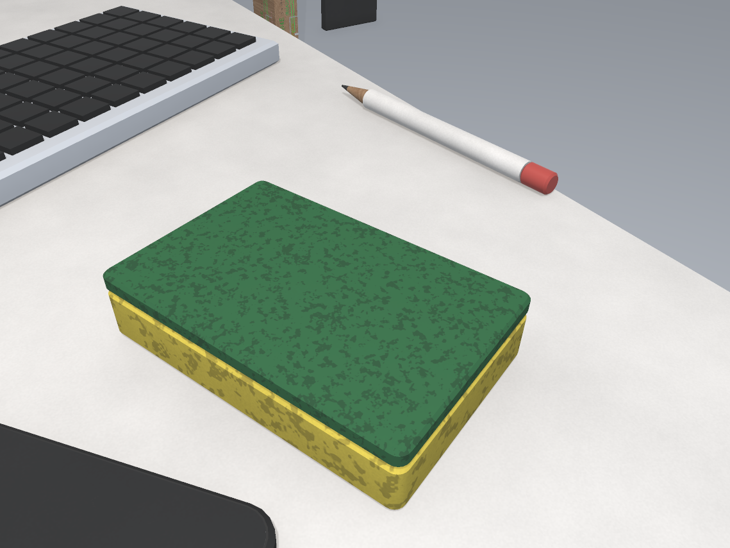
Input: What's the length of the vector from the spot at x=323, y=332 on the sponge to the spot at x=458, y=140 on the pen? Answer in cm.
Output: 16 centimetres.
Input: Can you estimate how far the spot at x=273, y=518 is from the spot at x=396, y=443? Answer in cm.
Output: 3.9 centimetres.
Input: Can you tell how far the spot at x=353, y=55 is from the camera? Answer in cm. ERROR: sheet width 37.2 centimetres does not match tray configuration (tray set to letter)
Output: 232.6 centimetres.
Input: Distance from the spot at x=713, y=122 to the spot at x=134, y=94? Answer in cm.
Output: 205.6 centimetres.
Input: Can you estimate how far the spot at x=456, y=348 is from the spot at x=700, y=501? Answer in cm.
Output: 7.4 centimetres.
